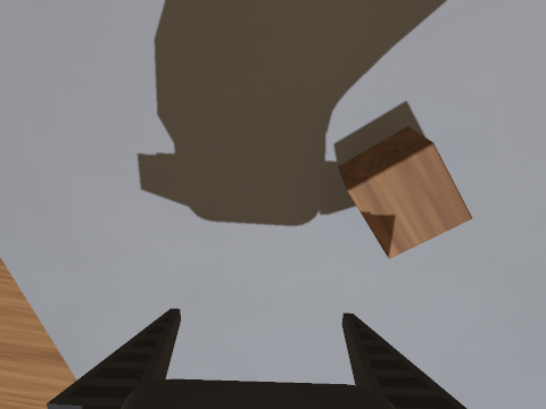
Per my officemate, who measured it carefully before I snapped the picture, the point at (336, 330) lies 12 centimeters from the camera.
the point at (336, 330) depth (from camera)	12 centimeters
